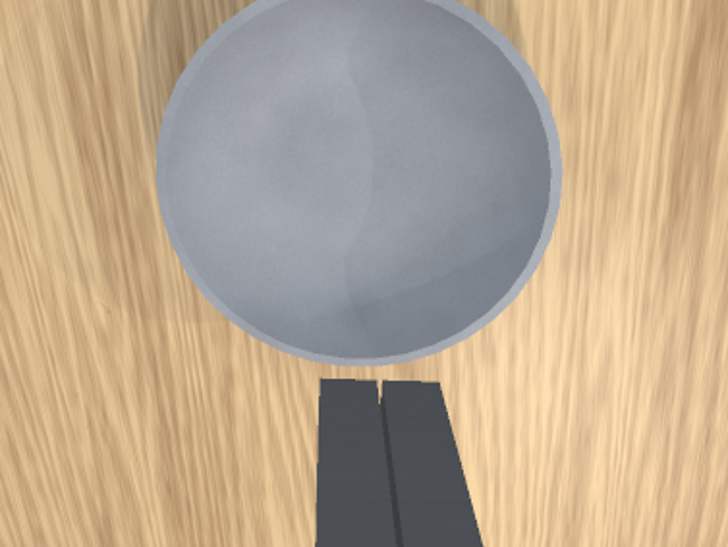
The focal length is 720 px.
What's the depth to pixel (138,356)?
About 0.257 meters
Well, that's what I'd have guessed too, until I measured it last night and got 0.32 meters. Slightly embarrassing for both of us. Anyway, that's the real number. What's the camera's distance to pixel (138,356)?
0.32 meters
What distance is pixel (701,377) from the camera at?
About 0.311 meters
